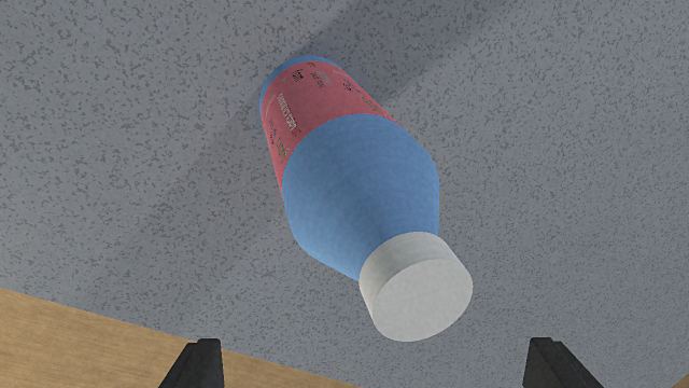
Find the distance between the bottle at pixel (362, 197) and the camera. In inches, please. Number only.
5.3
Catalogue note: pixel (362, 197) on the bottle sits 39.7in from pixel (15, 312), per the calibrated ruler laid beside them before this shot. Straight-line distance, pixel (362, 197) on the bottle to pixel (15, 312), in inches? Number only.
39.7
